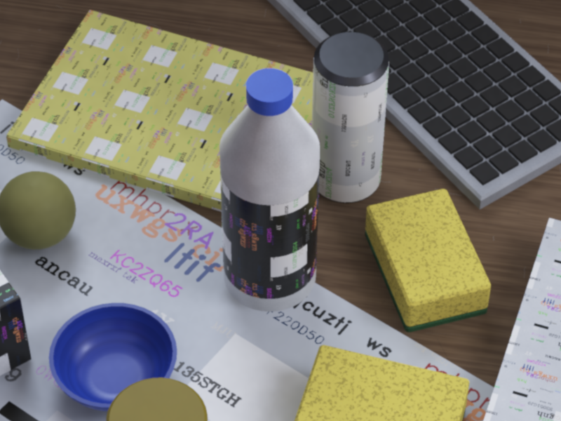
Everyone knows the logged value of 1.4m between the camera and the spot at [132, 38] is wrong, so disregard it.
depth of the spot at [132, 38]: 1.41m
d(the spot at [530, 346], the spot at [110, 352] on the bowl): 0.29m
